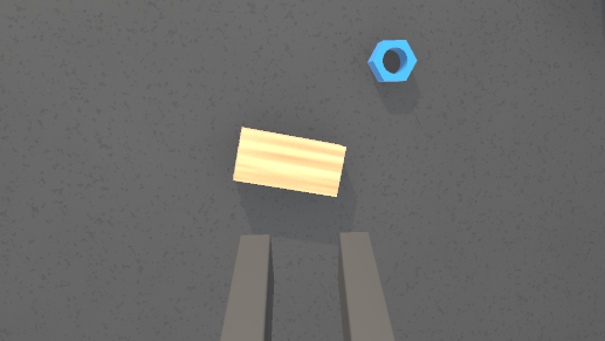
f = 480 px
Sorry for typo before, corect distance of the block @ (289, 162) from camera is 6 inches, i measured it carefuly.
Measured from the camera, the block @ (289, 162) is 6 inches away.
